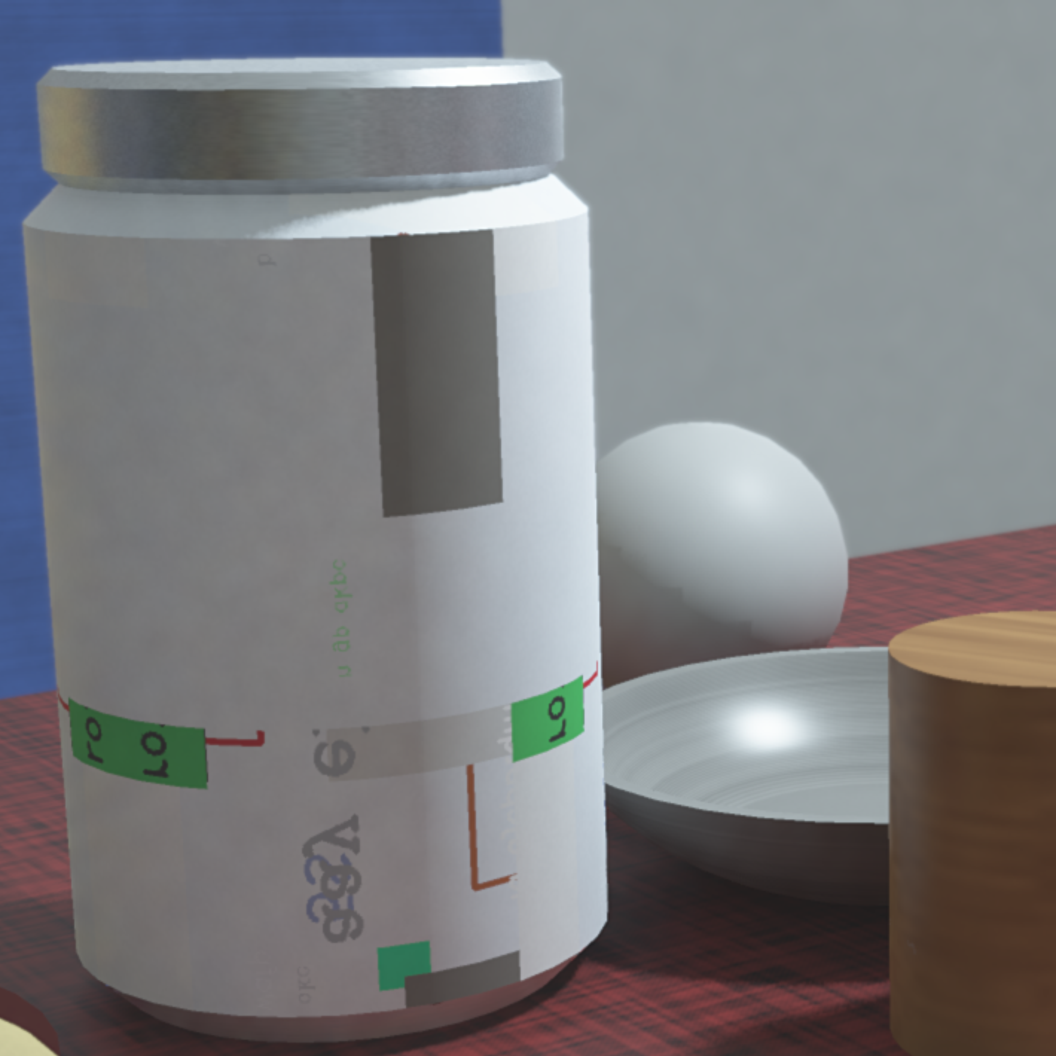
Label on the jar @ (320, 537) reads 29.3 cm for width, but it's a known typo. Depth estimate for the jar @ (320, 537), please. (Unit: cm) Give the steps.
True size ≈ 7.3 cm
Opposite edges: (48, 557), (597, 541)
Size in pixels = √((597 - 48)² + (557 - 541)²) = 549 px
Focal length ≈ 2720 px
Depth = focal length · true size / size in pixels = 2720 · 7.3 / 549 = 36.2 cm
